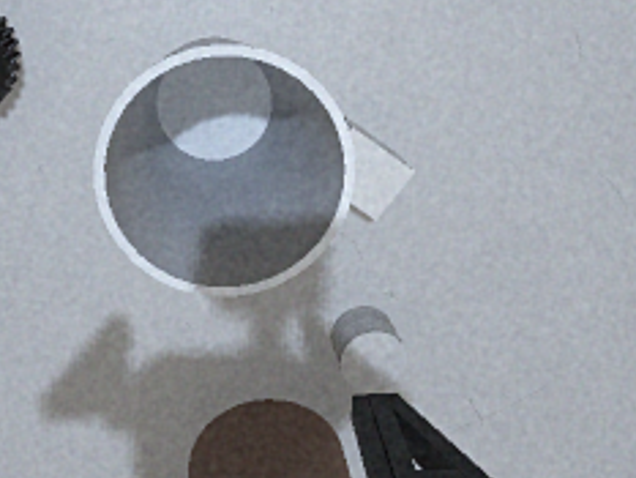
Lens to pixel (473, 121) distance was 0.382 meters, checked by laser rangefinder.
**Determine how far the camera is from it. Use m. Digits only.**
0.382

